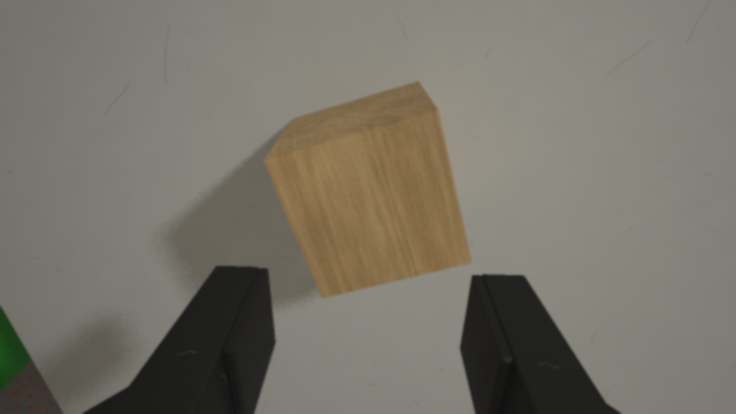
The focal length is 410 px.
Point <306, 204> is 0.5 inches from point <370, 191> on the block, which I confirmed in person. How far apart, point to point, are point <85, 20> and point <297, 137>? About 2.4 inches.
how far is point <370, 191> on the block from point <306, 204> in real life 0.5 inches.
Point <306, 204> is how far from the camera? About 3.1 inches.
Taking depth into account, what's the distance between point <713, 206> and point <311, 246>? About 4.5 inches.
